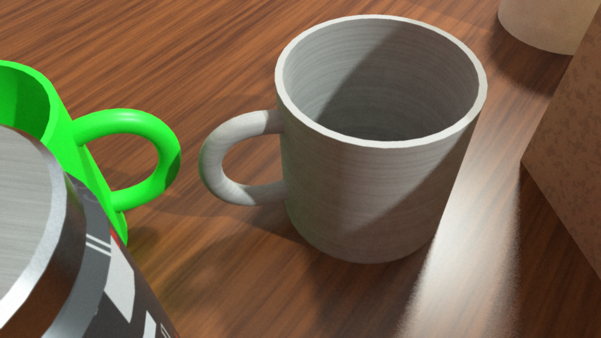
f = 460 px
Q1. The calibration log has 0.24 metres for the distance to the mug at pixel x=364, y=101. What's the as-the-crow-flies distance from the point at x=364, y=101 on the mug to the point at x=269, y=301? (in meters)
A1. 0.111 metres

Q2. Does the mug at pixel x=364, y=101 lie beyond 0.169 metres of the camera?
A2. yes

